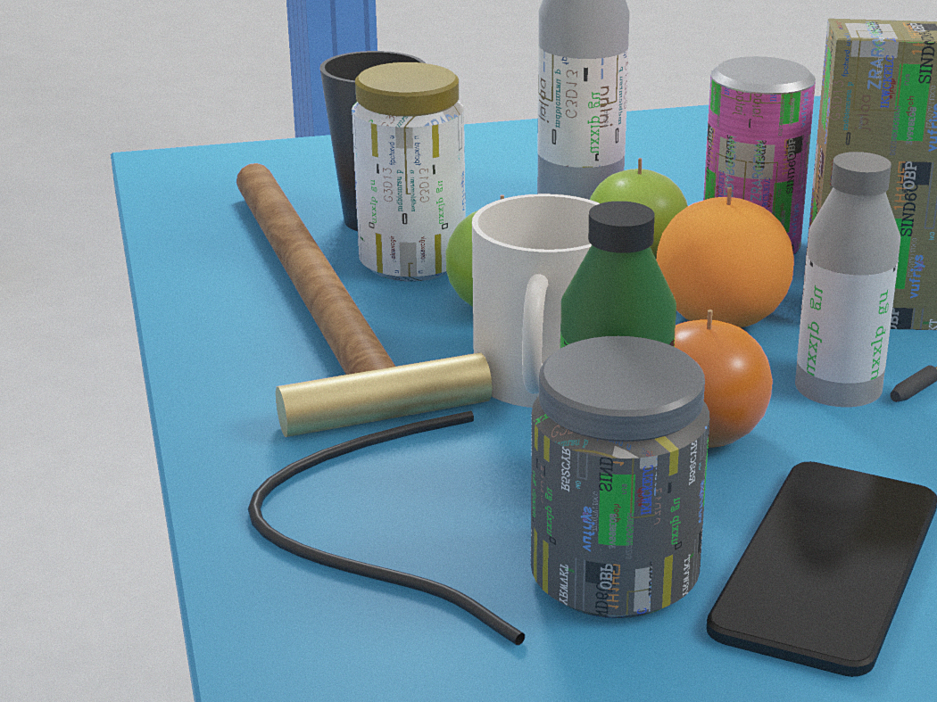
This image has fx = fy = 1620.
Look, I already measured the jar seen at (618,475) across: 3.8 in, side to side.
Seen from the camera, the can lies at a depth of 51.2 in.
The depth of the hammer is 45.3 in.
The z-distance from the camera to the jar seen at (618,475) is 34.1 in.
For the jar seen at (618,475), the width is 3.8 in.
